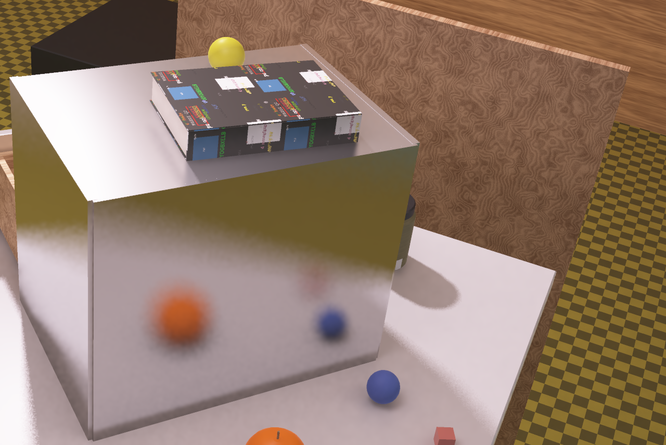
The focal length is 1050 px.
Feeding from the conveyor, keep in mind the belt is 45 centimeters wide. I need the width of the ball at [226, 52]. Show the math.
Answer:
Depth ~ 120.2 cm
Edges: (208, 53), (243, 50)
Apparent span = sqrt((243 - 208)**2 + (53 - 50)**2) = 35 px
Actual span = depth * apparent span / focal length = 120.2 * 35 / 1050 = 4.0 cm
